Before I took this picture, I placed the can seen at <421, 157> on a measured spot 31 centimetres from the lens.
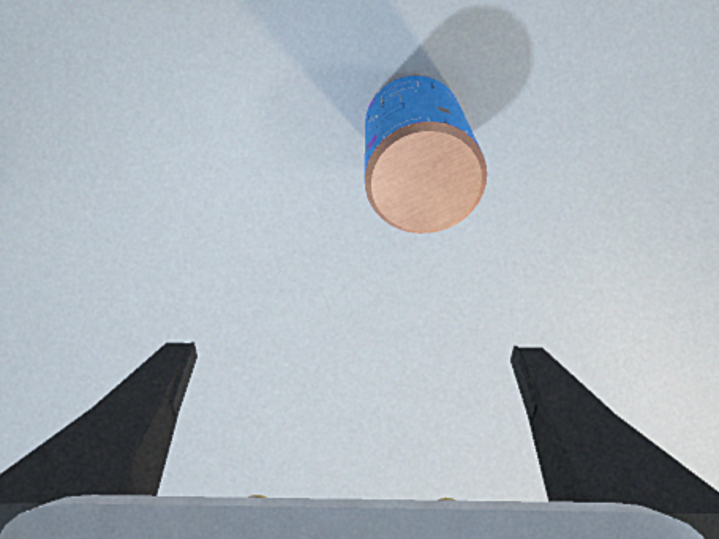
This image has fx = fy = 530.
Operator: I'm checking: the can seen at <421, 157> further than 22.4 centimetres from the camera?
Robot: Yes
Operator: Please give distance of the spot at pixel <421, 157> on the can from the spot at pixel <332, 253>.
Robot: 18.8 centimetres
